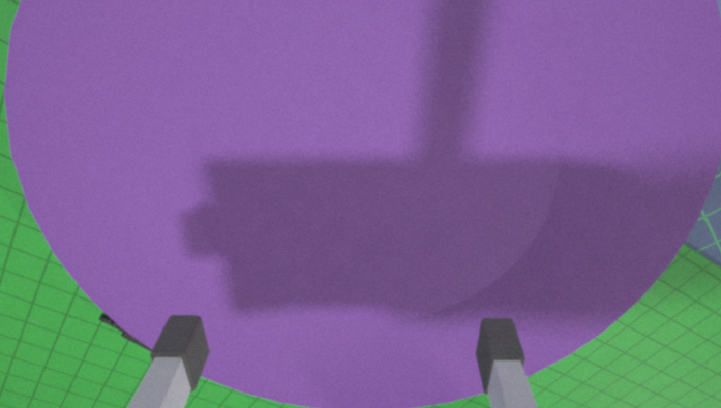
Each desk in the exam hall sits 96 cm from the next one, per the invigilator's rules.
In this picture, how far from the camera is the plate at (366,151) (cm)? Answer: roughly 18.9 cm
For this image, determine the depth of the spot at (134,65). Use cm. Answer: roughly 16.3 cm
